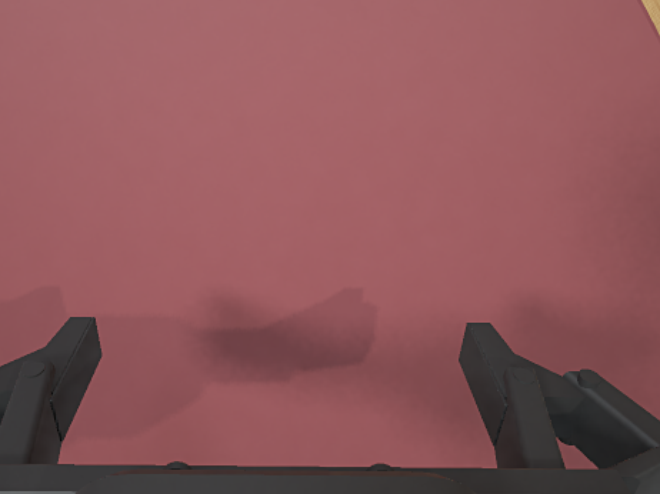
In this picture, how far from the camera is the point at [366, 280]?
7.3 inches
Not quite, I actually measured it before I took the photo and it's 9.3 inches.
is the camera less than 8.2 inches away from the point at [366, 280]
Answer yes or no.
no
